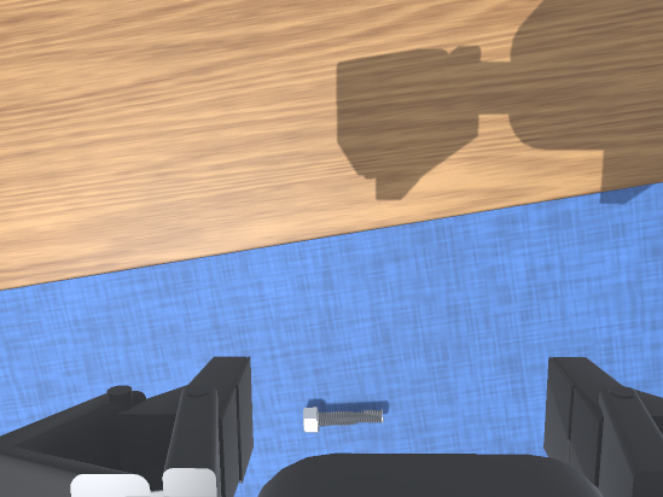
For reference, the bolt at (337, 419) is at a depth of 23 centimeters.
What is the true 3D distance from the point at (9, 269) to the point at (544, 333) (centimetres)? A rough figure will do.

19

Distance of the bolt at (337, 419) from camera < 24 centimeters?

Yes

